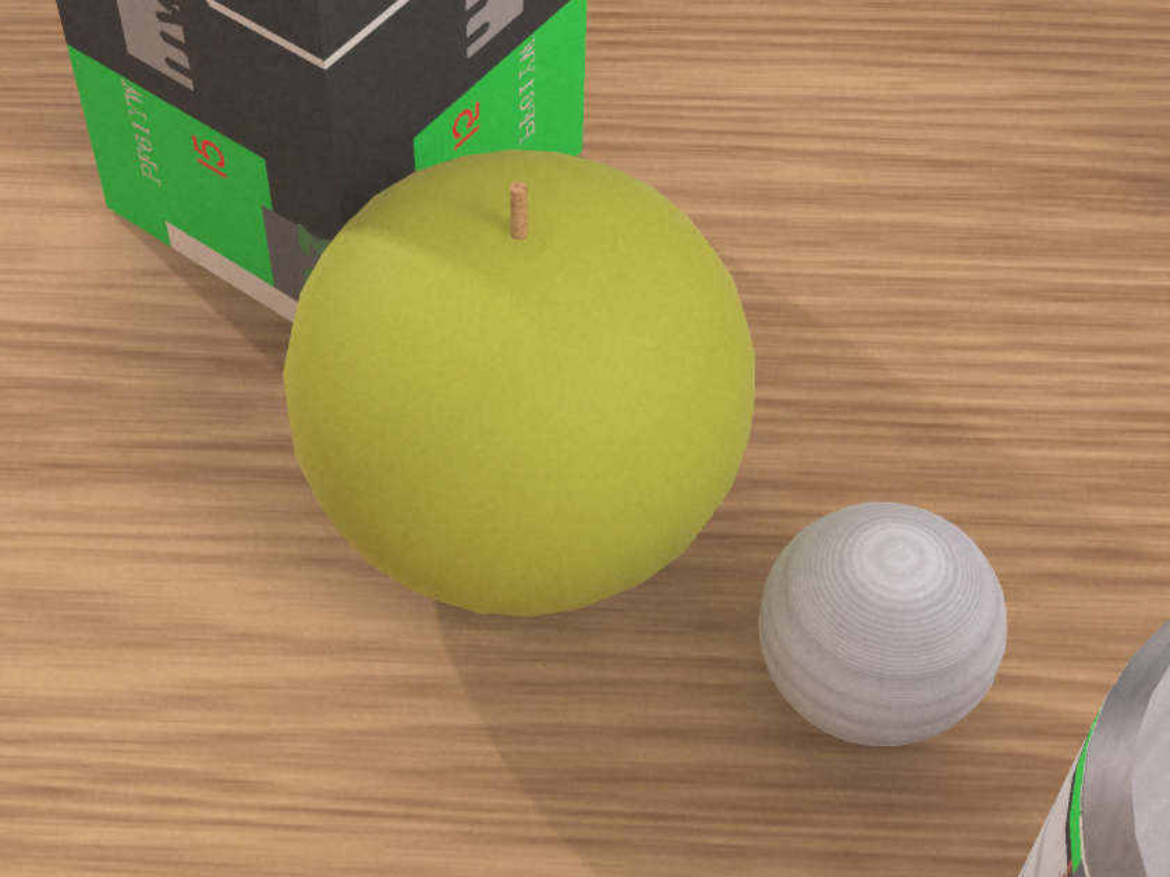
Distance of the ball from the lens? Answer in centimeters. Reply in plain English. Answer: Maybe 30 centimeters.
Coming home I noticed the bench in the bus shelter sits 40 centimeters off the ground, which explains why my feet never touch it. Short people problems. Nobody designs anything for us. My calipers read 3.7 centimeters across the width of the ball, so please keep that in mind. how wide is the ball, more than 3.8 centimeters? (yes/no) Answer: No.
